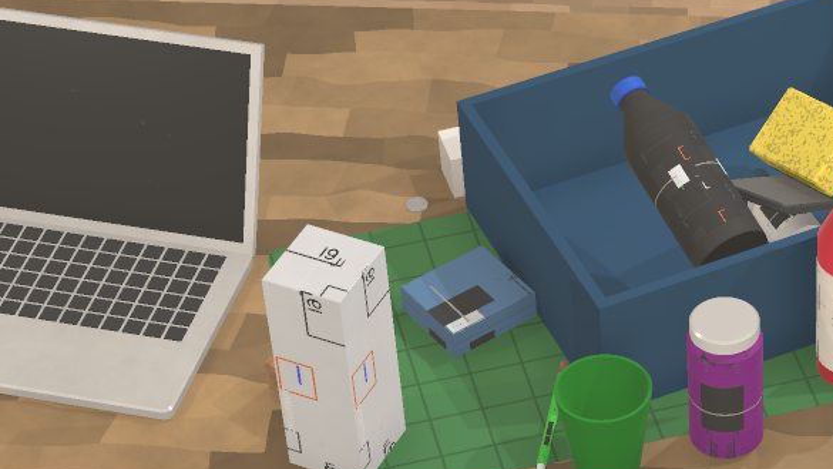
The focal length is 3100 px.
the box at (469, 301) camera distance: 2.63 metres
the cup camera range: 2.53 metres
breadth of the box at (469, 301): 0.09 metres
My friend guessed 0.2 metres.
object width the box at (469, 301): 0.09 metres
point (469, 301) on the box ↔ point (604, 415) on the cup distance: 0.18 metres
